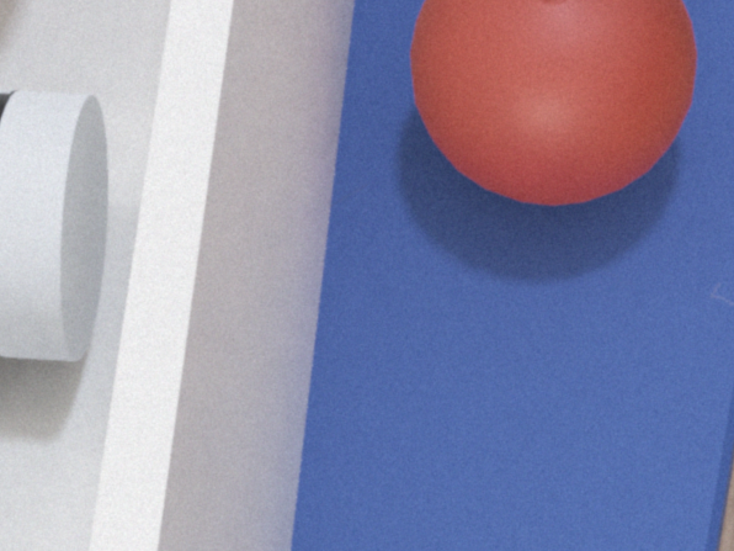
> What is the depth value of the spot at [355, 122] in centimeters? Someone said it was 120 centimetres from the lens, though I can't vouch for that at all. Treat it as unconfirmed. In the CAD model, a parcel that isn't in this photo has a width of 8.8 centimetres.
It's 73.5 centimetres away.
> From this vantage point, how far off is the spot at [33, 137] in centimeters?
Maybe 66.9 centimetres.
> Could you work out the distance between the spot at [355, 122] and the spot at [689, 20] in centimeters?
Around 8 centimetres, point to point.
